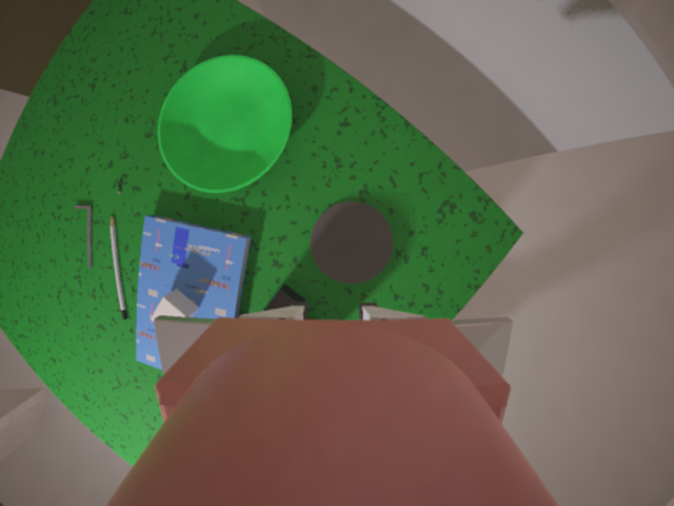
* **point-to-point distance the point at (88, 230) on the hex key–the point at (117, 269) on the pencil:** 7 cm
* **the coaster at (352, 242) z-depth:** 38 cm
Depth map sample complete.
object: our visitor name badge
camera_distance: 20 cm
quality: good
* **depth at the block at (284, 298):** 36 cm
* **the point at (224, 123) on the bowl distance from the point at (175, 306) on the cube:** 21 cm
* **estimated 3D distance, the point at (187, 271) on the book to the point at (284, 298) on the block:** 12 cm
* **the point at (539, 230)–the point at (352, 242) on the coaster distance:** 109 cm
